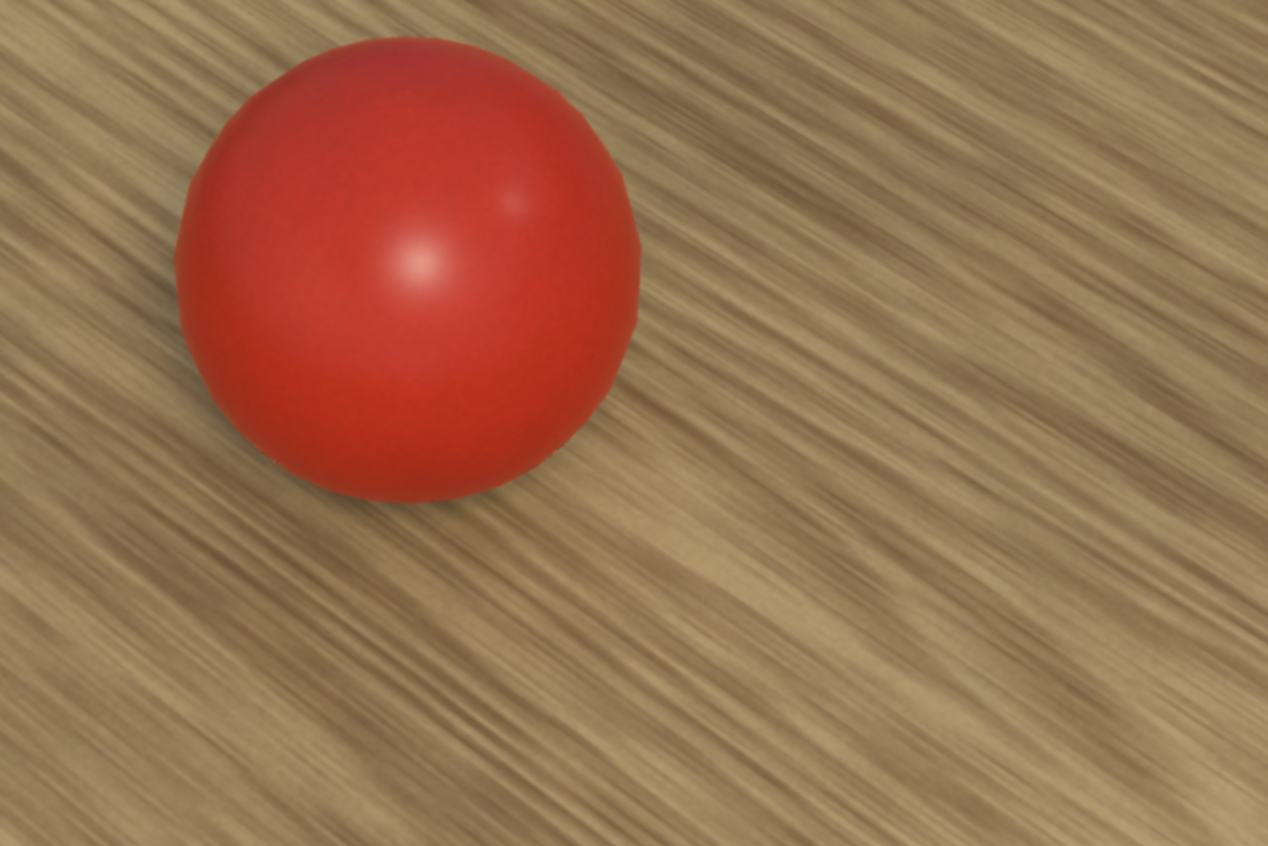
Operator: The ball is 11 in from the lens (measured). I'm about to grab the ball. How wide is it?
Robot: 1.7 in
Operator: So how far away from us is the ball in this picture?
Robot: According to the information above, 11 in.
